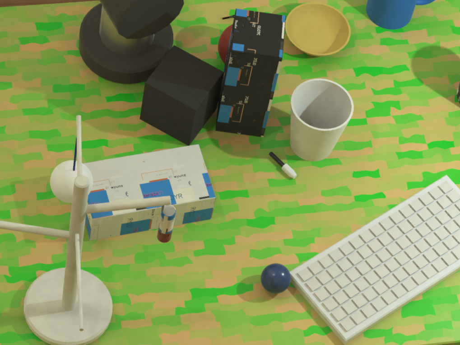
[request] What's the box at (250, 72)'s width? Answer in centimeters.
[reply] about 8 centimetres
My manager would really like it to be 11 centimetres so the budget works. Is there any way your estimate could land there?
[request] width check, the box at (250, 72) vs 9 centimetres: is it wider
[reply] nope
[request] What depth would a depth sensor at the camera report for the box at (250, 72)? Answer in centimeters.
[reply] about 275 centimetres
